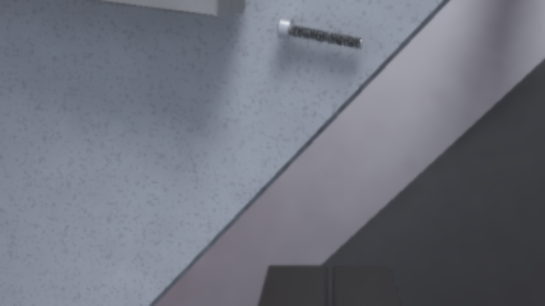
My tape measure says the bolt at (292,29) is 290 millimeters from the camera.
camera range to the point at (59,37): 341 millimeters
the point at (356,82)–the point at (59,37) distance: 175 millimeters
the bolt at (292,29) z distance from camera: 290 millimeters
